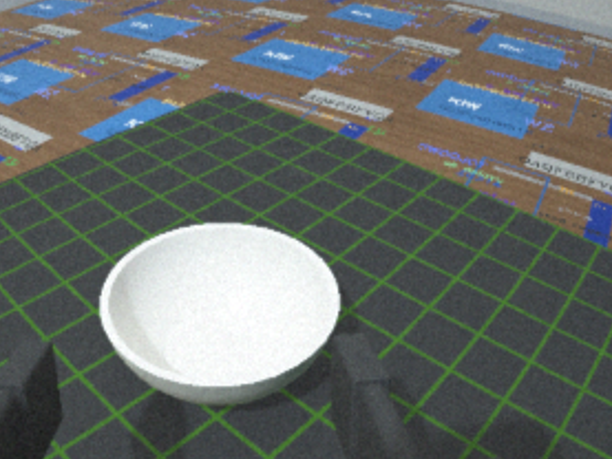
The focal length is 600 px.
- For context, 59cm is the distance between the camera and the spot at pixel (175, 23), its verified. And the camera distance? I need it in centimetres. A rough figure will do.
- 59cm
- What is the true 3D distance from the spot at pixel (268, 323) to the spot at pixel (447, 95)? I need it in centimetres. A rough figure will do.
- About 29cm
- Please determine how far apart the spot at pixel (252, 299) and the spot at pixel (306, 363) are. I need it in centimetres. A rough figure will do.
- About 6cm
